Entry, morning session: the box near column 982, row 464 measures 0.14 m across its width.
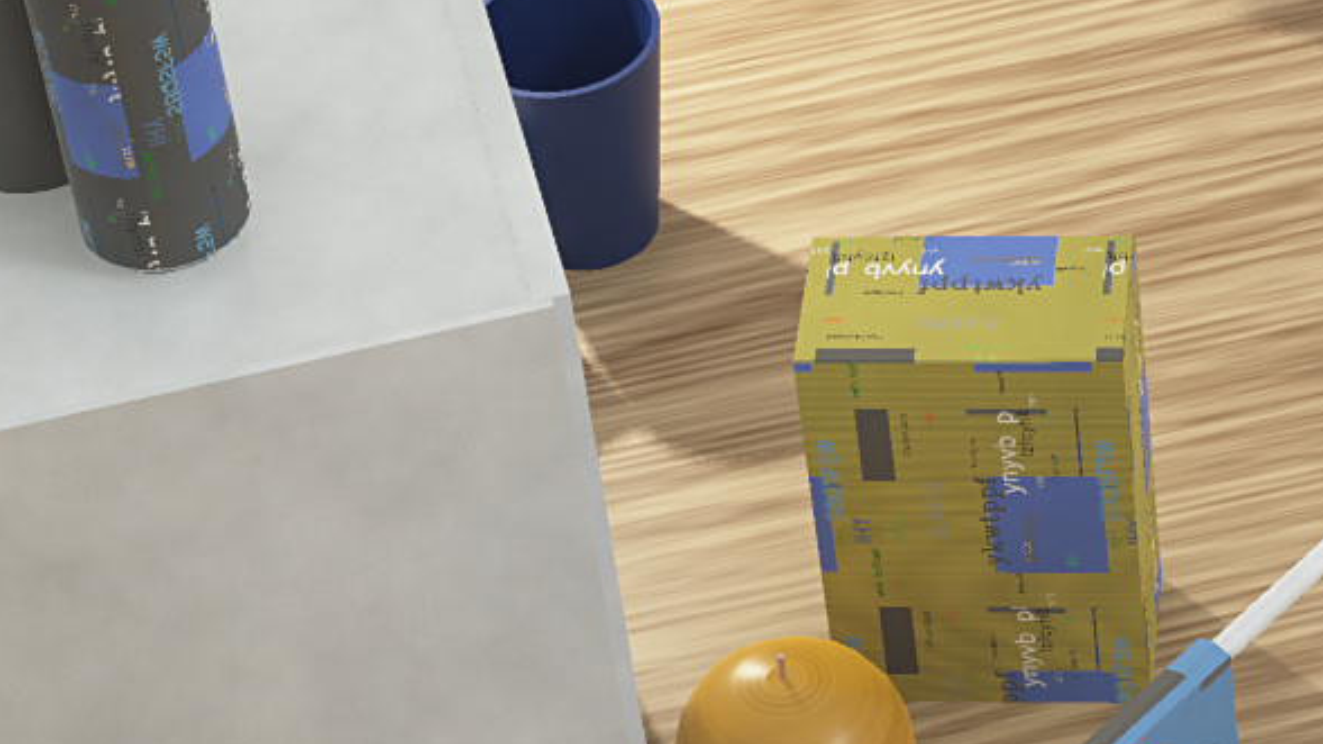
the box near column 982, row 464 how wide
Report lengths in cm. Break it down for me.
Physical size ~ 14.0 cm (as stated)
So the width is 14.0 cm.
